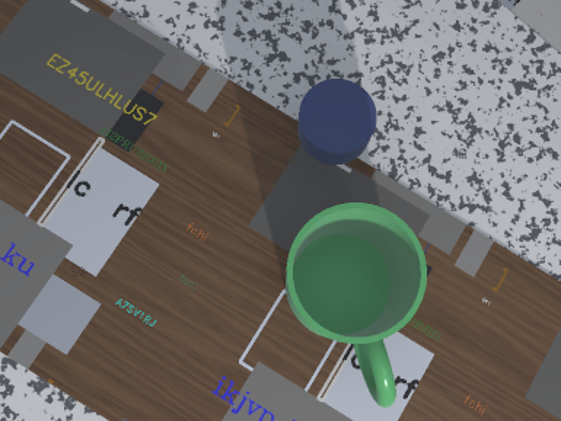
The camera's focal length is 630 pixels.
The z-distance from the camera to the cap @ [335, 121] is 384 mm.
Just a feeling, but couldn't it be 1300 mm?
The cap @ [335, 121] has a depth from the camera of 384 mm.
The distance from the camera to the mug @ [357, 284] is 391 mm.
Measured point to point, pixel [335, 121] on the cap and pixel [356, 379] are 158 mm apart.
